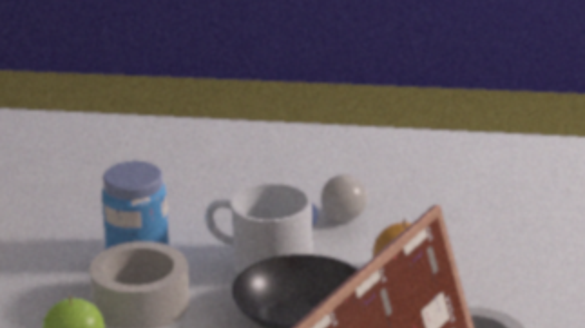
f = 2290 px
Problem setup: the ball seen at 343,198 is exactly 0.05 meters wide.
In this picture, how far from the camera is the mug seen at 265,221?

around 2.43 meters

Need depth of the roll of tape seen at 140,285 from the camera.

around 2.39 meters

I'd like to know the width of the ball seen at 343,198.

0.05 meters

